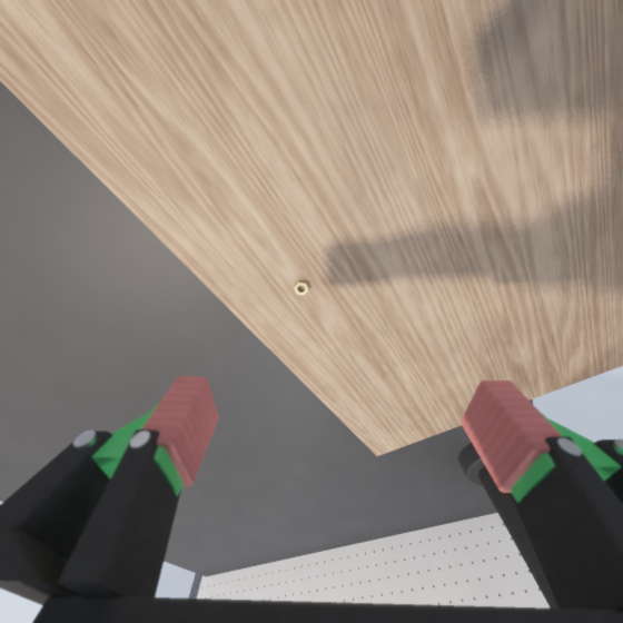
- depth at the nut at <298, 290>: 185 mm
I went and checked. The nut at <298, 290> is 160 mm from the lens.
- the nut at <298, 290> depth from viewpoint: 160 mm
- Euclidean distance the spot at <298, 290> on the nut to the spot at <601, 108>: 179 mm
